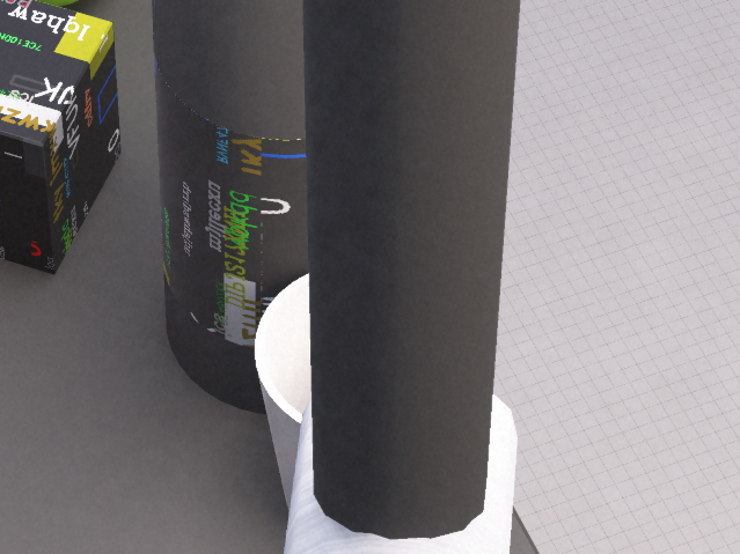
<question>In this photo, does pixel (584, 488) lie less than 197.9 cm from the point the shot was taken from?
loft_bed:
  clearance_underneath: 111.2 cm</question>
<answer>Yes.</answer>
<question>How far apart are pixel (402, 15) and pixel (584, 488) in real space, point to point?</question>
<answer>115.2 cm.</answer>
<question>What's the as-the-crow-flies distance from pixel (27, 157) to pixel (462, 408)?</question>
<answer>31.3 cm.</answer>
